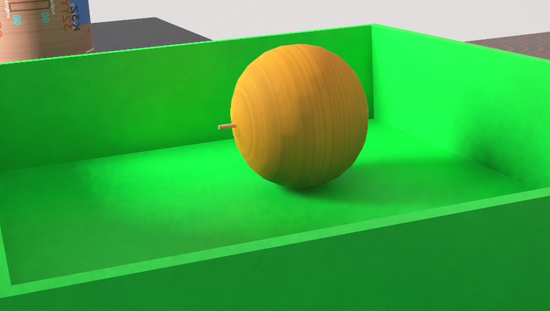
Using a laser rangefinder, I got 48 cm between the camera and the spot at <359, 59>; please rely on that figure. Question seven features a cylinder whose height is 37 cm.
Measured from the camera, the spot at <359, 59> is 48 cm away.
